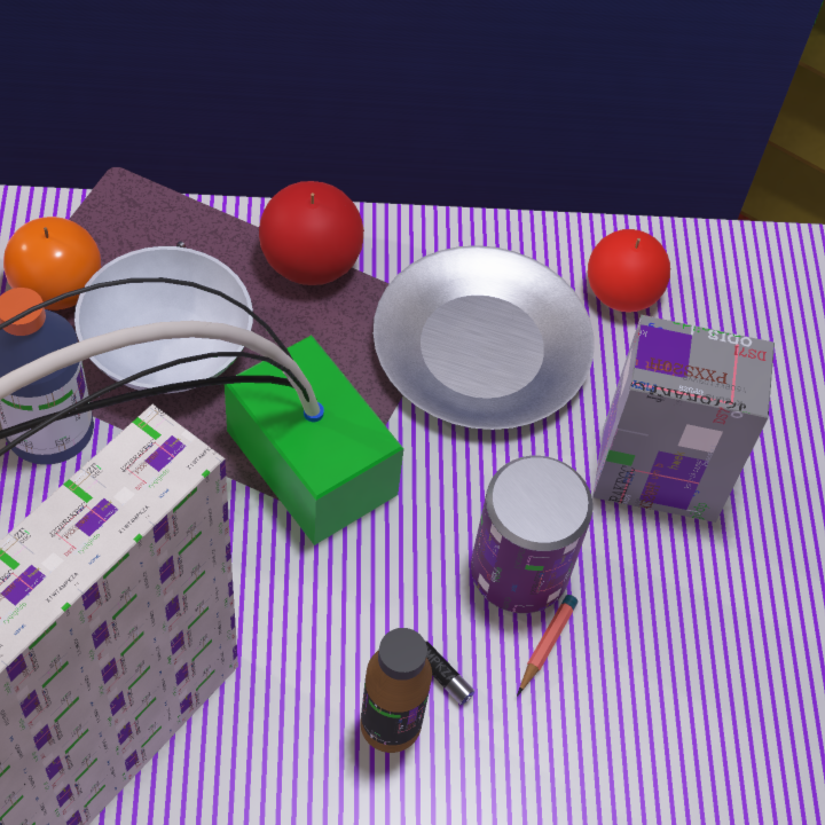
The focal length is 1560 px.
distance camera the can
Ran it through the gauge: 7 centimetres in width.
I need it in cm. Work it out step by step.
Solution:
Real size = 7.0 cm (as stated)
Endpoints: (480, 517), (579, 550)
Apparent size = √((579 − 480)² + (550 − 517)²) = 104 px
Distance from the camera = focal length × real size / apparent size = 1560 × 7.0 / 104 = 105.0 cm
